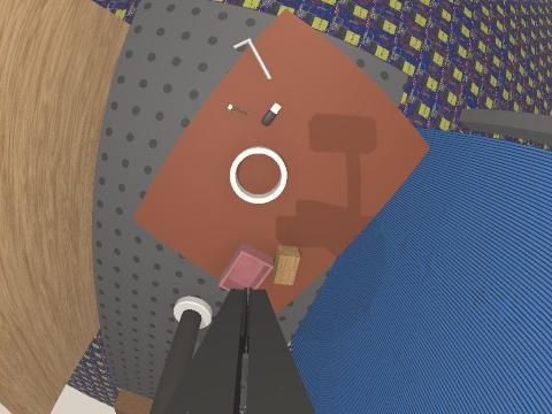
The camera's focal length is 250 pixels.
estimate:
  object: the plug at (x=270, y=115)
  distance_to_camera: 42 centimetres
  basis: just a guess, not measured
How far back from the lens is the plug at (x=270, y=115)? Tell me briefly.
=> Around 37.6 centimetres.
